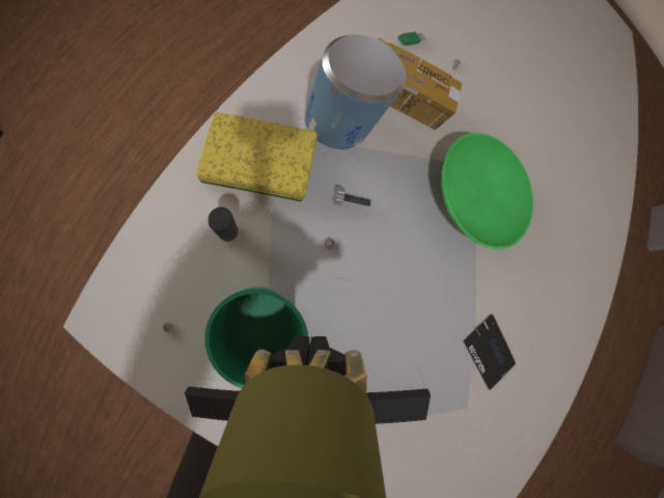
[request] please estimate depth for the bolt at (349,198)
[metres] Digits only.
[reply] 0.329
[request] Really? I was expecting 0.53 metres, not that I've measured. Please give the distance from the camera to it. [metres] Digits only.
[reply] 0.329
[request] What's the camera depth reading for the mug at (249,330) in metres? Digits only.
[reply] 0.303
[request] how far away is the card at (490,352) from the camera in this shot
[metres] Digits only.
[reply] 0.362
